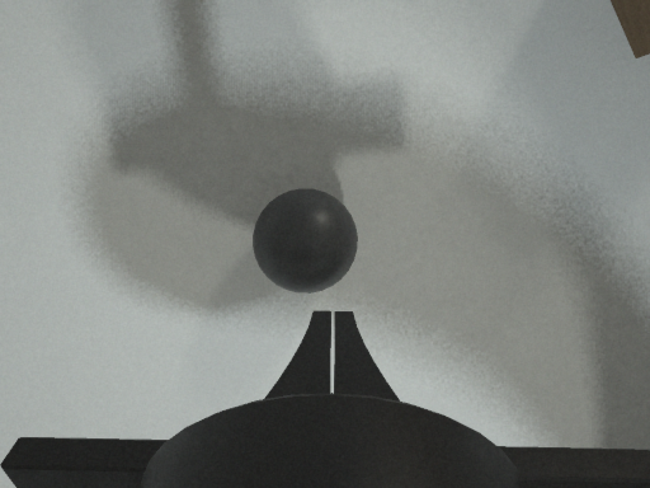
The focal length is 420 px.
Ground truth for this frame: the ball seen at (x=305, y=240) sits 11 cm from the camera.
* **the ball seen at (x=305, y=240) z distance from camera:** 11 cm
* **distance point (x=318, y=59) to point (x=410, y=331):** 9.7 cm
